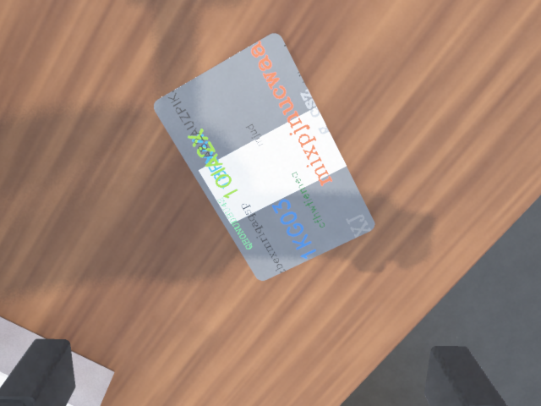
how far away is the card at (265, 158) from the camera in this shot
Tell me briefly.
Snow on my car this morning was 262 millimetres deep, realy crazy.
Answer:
Roughly 190 millimetres from the viewpoint.
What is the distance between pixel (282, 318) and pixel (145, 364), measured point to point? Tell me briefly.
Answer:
Estimated: 68 millimetres.
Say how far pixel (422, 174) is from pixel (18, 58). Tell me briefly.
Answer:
Straight line: 159 millimetres.
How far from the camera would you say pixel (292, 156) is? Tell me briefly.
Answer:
The depth is 190 millimetres.
